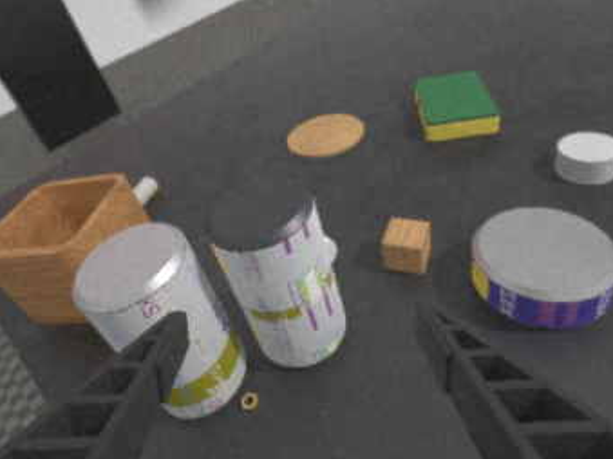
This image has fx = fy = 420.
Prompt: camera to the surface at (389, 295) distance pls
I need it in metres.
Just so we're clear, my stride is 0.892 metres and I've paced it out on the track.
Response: 0.326 metres.

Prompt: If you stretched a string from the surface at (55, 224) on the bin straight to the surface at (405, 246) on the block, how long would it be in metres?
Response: 0.346 metres.

